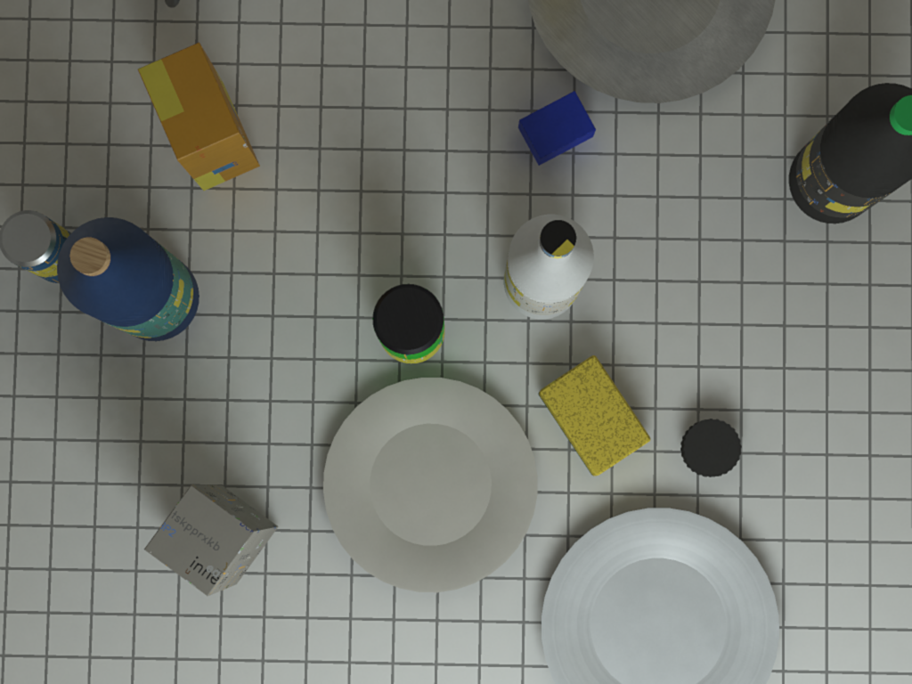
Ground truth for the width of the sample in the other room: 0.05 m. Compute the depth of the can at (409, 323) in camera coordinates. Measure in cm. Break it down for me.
Physical span ≈ 6.5 cm
Edge pixels: (373, 323), (443, 323)
Span in the image = 443 − 373 = 70 px
Focal length ≈ 1740 px
Distance = focal length × physical span ÷ span in the image = 1740 × 6.5 ÷ 70 = 161.6 cm
